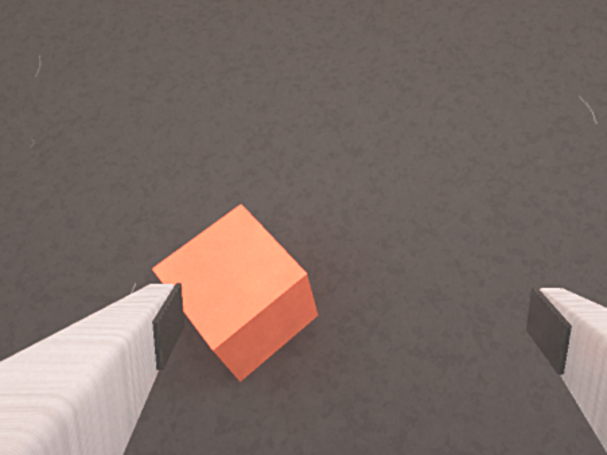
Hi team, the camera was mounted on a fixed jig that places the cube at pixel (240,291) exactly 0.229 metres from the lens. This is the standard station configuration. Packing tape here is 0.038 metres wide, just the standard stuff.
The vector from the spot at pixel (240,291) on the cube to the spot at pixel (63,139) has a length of 0.207 metres.
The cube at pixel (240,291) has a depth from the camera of 0.229 metres.
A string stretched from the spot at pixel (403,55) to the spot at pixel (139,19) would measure 0.215 metres.
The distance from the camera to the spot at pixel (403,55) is 0.36 metres.
